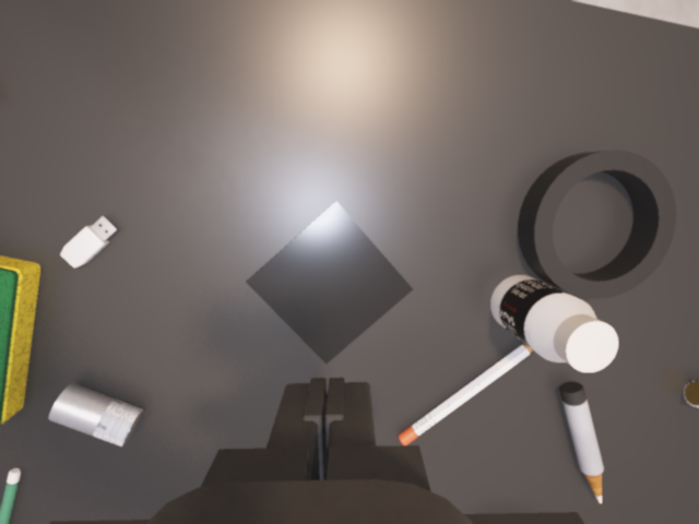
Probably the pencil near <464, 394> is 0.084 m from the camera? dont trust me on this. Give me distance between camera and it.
0.323 m

